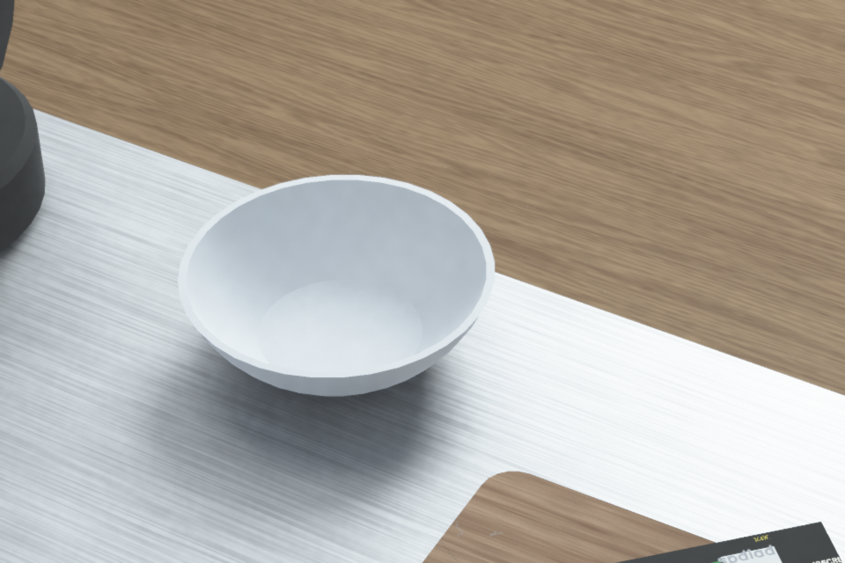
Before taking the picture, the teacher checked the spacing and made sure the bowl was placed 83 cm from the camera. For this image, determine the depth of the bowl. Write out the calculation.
Distance from the camera ≈ 83.0 cm (given)
Answer: 83.0 cm
